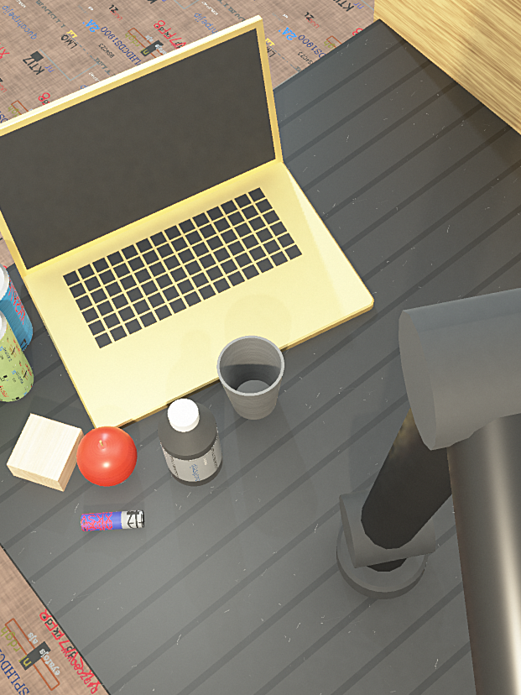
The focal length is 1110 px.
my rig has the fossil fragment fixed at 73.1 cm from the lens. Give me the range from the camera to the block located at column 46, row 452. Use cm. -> The block located at column 46, row 452 sits about 118.6 cm away.
